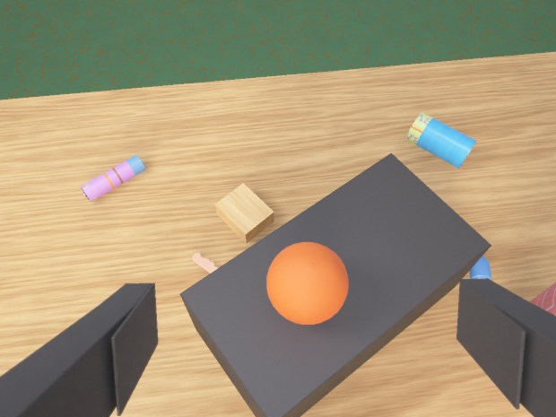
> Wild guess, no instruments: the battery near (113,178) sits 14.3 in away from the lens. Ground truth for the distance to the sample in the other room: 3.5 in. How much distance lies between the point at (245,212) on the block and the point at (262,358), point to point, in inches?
About 5.3 in
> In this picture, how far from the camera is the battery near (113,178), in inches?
About 15 in
